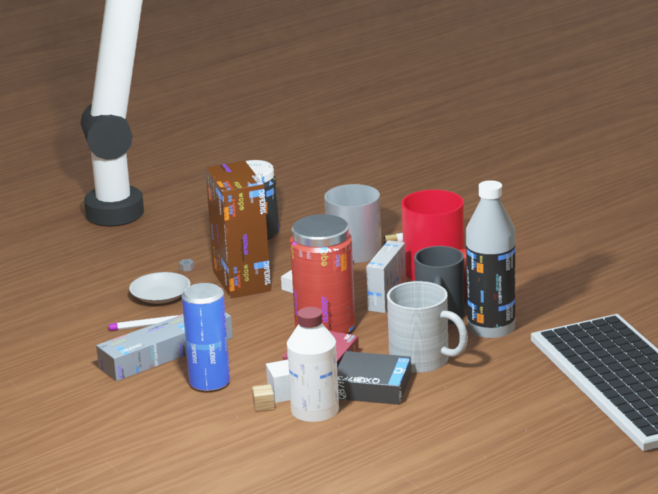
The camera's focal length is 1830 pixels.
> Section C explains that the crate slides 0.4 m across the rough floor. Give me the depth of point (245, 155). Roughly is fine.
3 m.
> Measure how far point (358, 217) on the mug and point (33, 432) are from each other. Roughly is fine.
0.6 m.
